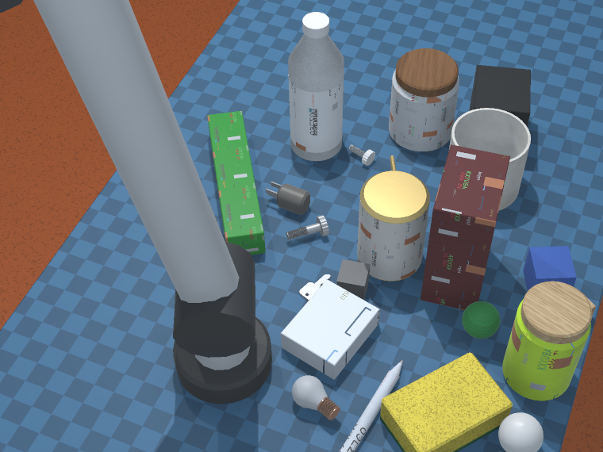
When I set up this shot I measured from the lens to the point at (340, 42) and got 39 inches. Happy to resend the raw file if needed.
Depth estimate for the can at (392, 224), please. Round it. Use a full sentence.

The distance between the lens and the can at (392, 224) is 29 inches.

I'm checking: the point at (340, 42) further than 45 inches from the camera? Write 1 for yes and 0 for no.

0

